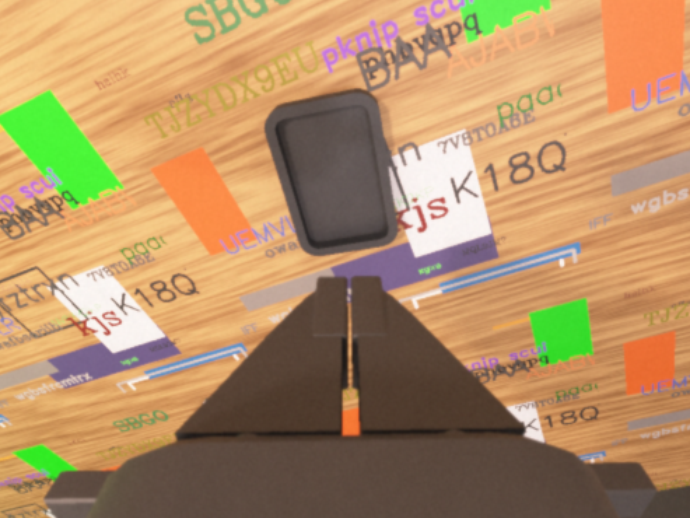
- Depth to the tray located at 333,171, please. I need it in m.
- Close to 0.226m.
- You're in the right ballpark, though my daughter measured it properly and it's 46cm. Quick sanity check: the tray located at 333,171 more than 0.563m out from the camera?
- No.
